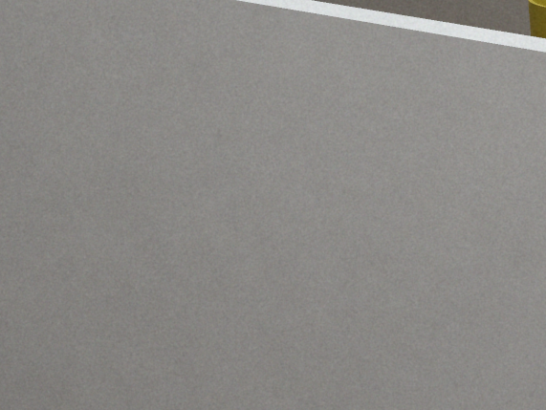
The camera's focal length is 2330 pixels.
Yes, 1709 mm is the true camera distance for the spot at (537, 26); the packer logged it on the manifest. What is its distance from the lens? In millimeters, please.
1709 mm
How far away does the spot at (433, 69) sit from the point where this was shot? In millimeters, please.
905 mm
